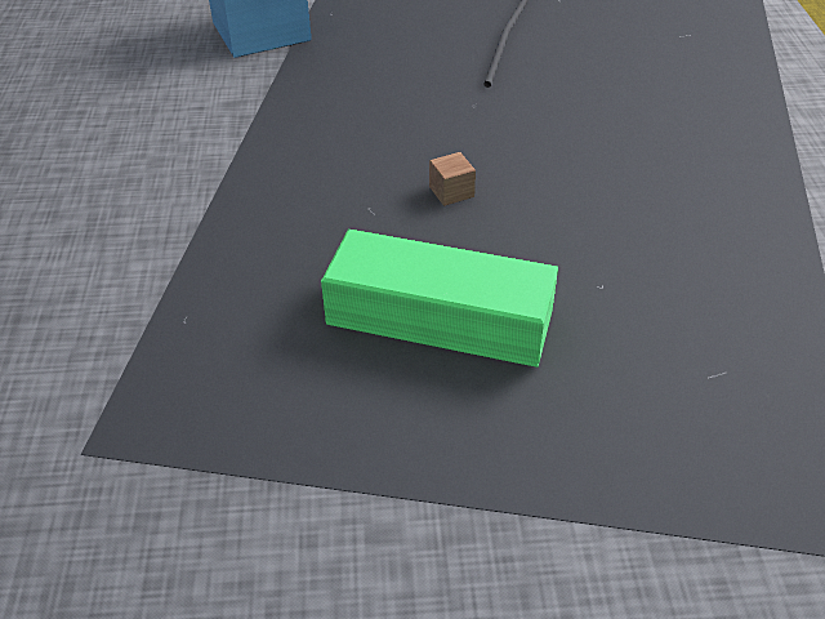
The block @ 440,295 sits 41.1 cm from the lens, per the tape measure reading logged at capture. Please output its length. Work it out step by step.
Depth = 41.1 cm (your figure)
Opposite edges: (327, 272), (549, 317)
Span in the image = √((549 - 327)² + (317 - 272)²) = 227 px
Focal length ≈ 900 px
Physical span = depth · span in the image / focal length = 41.1 · 227 / 900 = 10.4 cm
